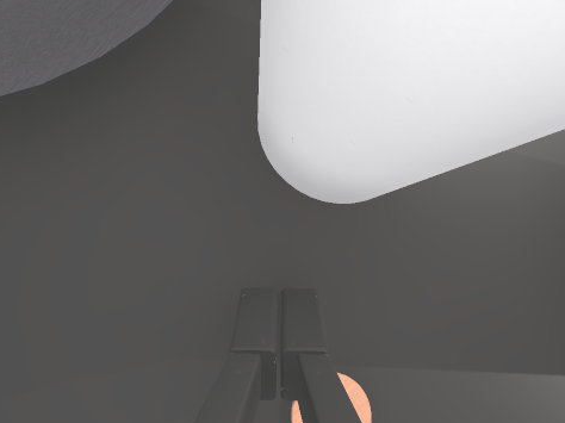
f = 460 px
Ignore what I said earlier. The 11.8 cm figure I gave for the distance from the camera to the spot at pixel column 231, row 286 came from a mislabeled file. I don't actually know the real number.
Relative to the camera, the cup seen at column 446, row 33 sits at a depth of 4.9 cm.
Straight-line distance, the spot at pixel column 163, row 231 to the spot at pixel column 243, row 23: 7.9 cm.
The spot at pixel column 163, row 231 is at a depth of 13.9 cm.
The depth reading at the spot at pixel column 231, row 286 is 13.9 cm.
